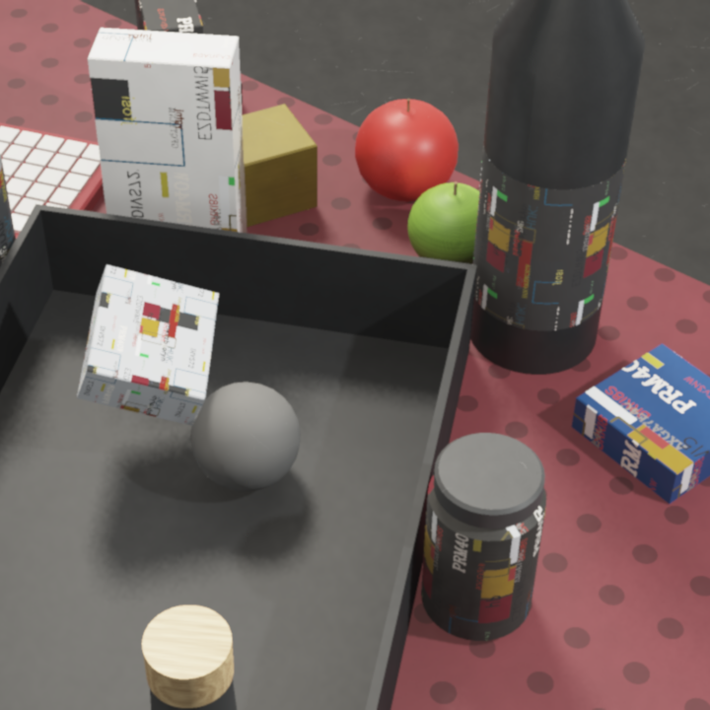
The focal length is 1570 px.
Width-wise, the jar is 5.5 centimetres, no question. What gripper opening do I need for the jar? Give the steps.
True span = 5.5 cm (your figure)
So the width is 5.5 cm.
